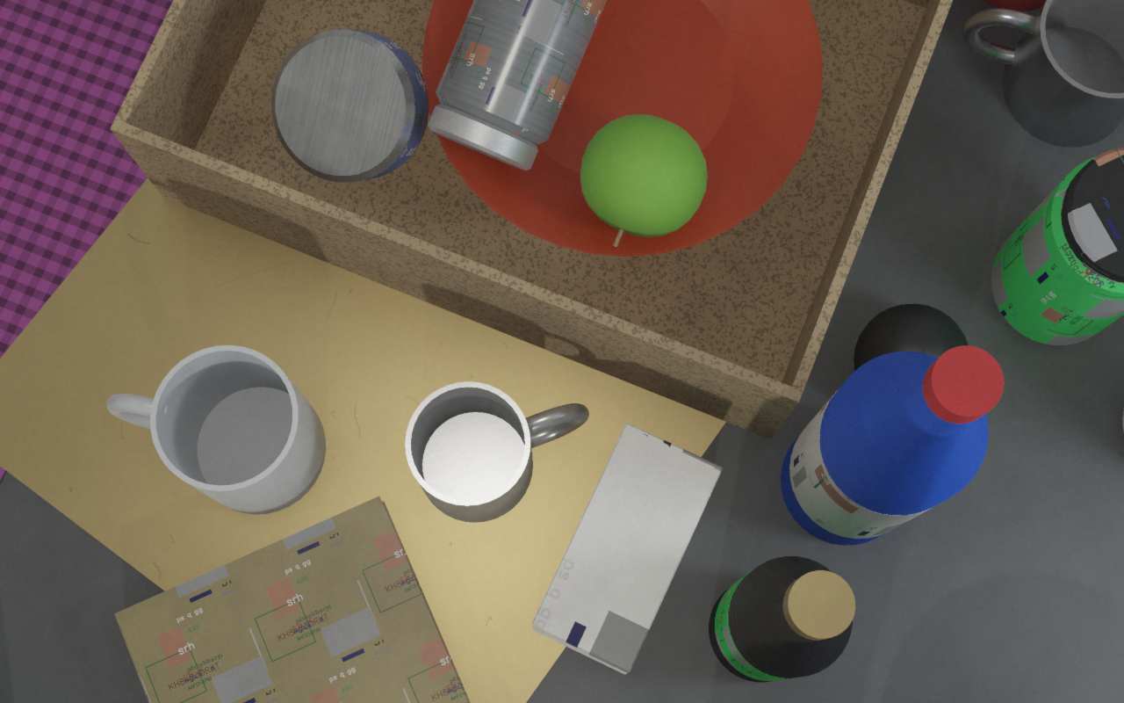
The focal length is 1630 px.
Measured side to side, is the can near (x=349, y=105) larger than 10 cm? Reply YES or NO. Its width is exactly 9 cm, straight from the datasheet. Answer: NO.
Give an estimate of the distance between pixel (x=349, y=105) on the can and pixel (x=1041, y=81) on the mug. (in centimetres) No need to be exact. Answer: Pixel (x=349, y=105) on the can and pixel (x=1041, y=81) on the mug are 41 cm apart.
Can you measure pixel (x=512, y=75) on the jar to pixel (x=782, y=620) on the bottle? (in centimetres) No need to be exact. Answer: A straight line from pixel (x=512, y=75) on the jar to pixel (x=782, y=620) on the bottle would be 33 cm long.
